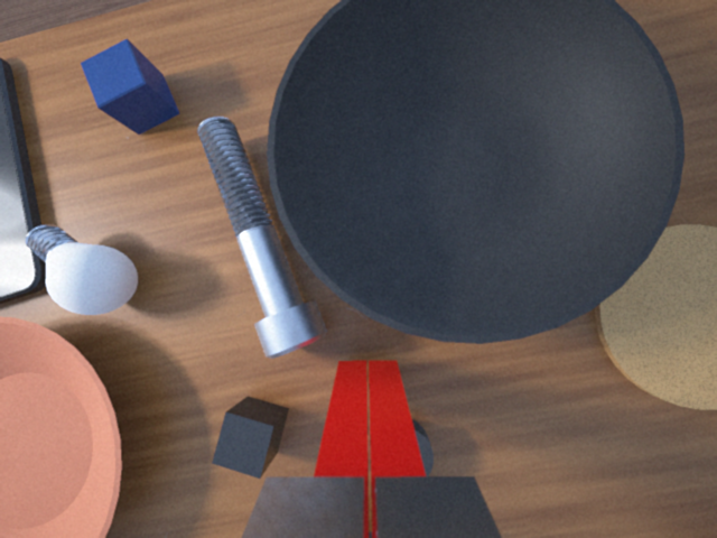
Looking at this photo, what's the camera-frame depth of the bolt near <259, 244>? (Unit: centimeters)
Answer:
Depth: 14.8 centimetres.
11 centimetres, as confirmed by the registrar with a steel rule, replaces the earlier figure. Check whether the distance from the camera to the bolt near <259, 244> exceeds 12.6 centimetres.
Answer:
No
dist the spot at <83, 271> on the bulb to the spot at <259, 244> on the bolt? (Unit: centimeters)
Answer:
Straight line: 6.1 centimetres.
